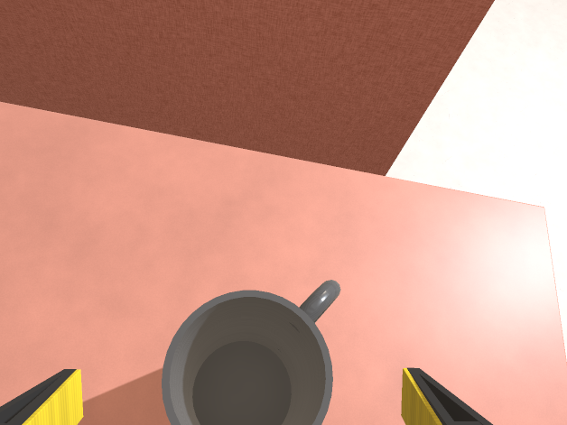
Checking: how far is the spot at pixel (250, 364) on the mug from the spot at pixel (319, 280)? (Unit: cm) 7.6 cm
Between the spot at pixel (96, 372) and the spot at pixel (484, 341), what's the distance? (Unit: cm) 26.3 cm
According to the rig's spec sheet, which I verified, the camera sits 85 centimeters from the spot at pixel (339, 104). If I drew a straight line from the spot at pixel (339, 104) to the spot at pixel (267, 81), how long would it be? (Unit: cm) 14.9 cm
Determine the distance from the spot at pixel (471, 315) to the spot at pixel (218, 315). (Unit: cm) 22.2 cm
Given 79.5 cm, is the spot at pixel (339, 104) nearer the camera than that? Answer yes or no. no
